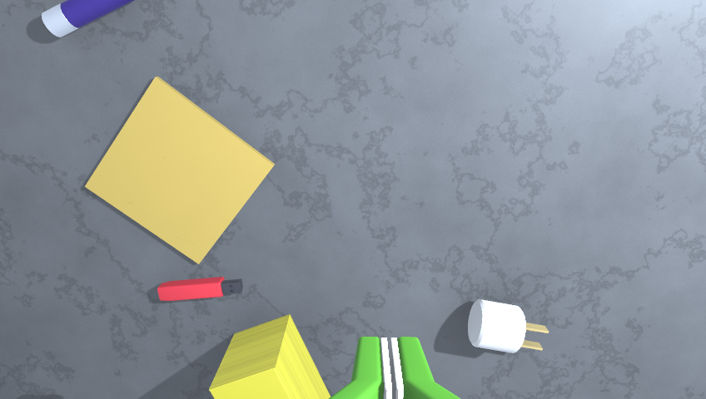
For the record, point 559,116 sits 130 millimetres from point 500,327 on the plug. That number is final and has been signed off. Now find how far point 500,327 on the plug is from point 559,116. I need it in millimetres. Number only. 130
